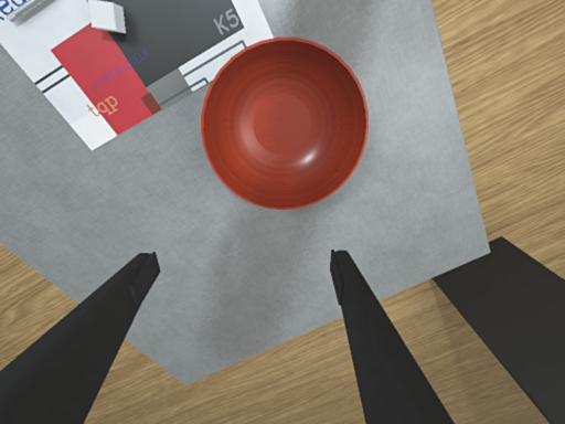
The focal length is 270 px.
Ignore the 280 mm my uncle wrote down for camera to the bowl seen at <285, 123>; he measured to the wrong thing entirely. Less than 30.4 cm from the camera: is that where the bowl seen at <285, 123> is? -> no
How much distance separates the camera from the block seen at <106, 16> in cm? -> 29.3 cm
